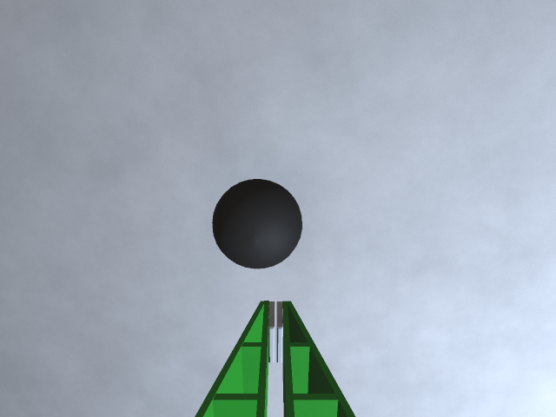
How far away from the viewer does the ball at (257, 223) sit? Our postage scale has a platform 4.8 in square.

8.3 in

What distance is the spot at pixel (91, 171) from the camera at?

10.7 in

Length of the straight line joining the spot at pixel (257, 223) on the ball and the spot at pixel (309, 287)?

4.4 in

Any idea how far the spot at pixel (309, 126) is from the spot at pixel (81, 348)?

12 in

